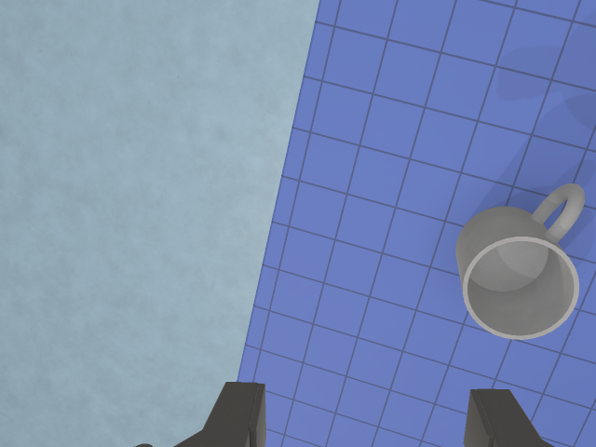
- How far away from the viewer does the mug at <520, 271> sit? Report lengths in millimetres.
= 408
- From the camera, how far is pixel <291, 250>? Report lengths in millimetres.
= 450
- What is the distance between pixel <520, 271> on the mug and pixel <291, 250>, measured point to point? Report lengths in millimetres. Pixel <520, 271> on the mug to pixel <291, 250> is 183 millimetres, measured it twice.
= 183
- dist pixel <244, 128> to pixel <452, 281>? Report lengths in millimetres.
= 1053
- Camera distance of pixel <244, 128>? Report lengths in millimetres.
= 1402
